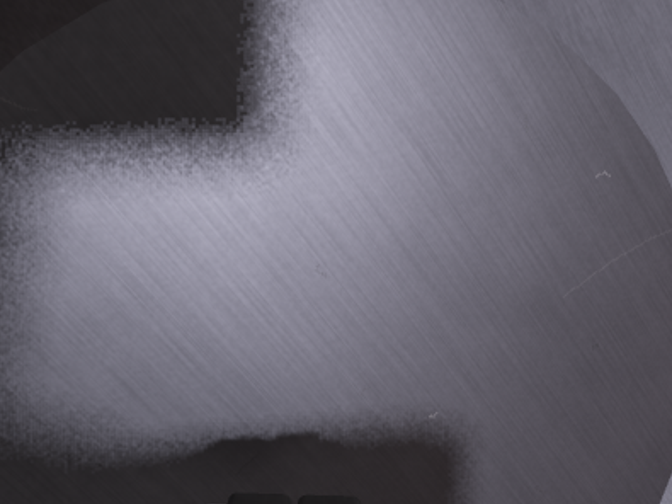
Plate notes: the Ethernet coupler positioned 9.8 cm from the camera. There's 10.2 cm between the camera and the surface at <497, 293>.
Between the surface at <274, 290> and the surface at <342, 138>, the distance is 2 cm.
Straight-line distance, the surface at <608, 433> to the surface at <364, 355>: 4 cm.
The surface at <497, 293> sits 10.2 cm from the camera.
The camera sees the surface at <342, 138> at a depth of 9.3 cm.
